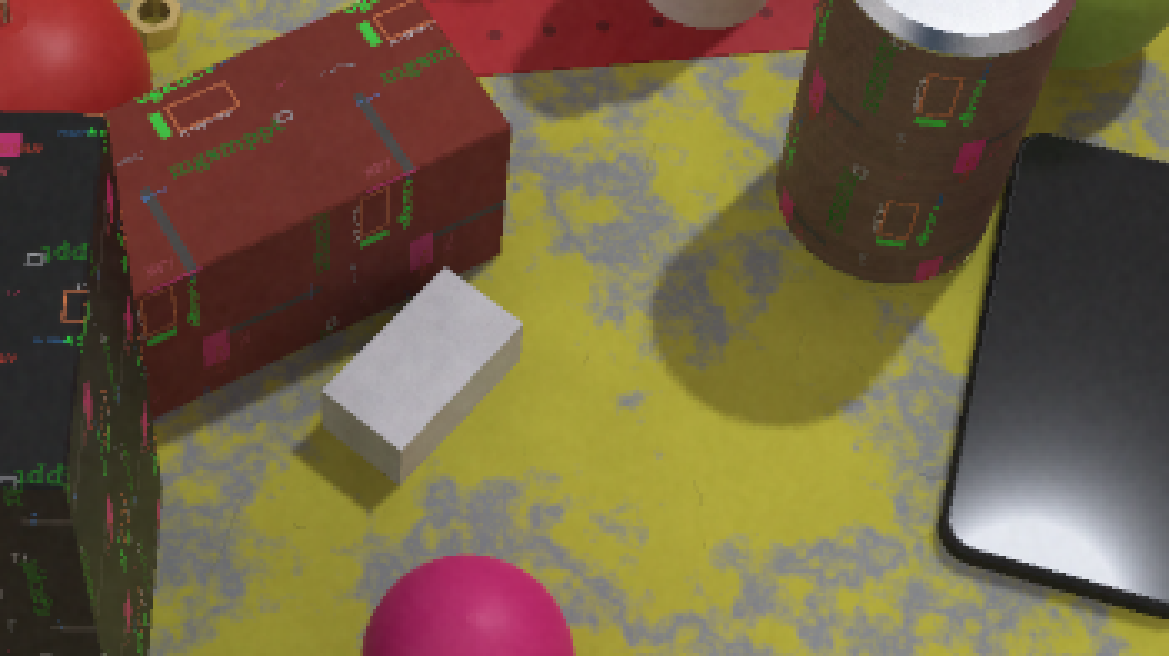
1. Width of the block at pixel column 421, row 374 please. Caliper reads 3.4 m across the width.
3.4 m can't be right. It looks like about 3.4 cm.
